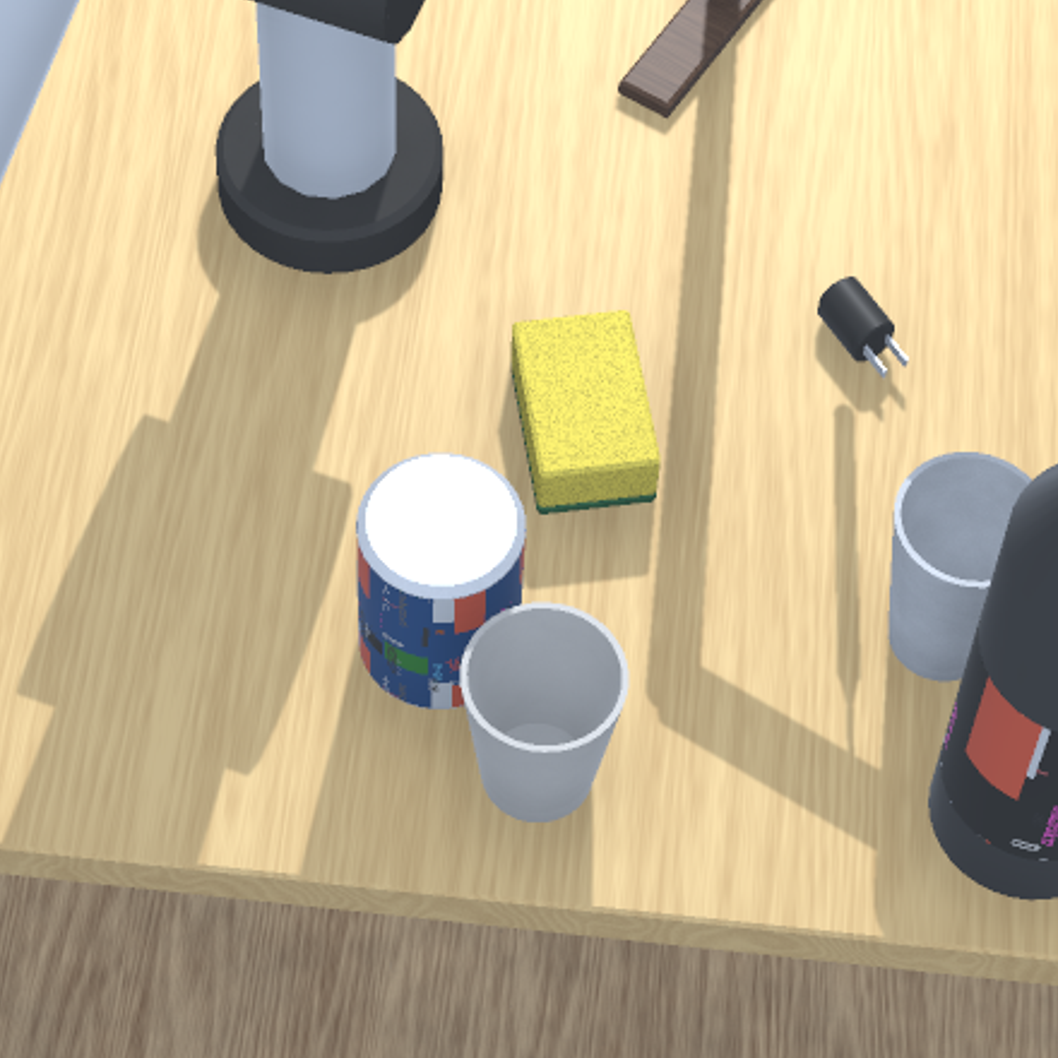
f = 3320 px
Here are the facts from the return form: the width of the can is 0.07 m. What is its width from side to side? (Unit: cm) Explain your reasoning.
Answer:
Physical span ~ 7.0 cm (from the question)
Answer: 7.0 cm
